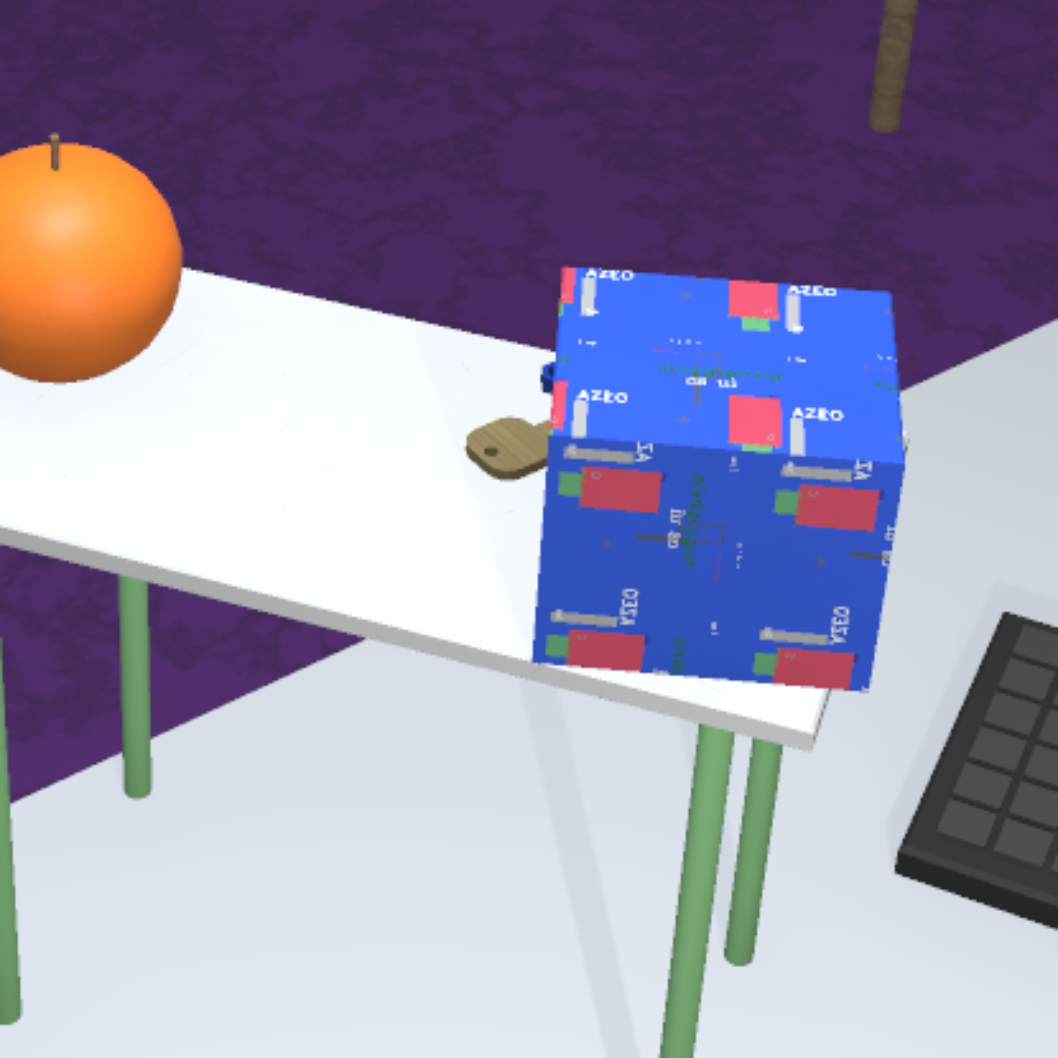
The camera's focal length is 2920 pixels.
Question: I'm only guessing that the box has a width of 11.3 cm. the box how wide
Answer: ~8.3 cm.

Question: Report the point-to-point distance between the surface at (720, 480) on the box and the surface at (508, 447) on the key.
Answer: ~11.4 cm.

